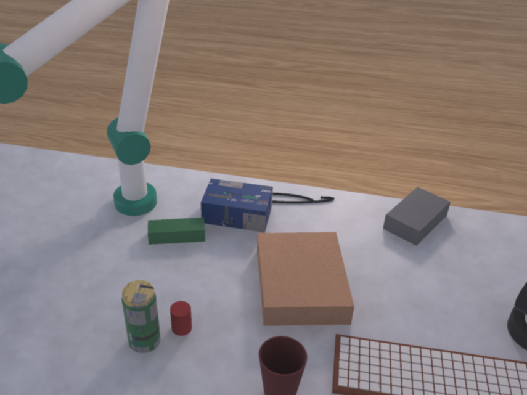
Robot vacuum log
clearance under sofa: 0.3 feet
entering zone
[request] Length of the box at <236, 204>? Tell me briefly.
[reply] 0.5 feet.
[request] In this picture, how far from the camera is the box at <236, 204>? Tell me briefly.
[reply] Depth: 4.8 feet.
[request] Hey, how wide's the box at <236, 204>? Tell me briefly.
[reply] Around 0.4 feet, I'd say.
